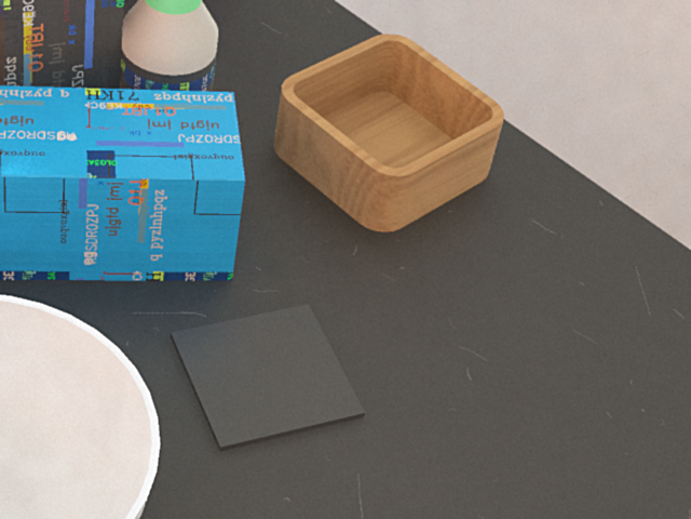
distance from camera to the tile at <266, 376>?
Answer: ~28.8 inches.
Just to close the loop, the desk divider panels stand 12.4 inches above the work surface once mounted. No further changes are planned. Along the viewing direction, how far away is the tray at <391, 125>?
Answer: ~34.7 inches.
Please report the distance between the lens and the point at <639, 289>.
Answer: ~32.2 inches.
